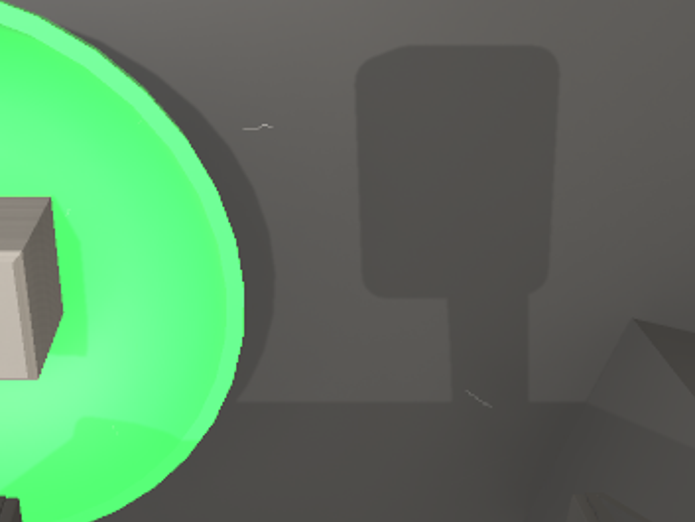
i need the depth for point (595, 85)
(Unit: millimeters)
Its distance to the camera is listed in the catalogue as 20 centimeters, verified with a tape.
200 mm

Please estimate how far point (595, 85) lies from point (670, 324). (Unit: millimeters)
71 mm

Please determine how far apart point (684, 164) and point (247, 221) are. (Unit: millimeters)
105 mm

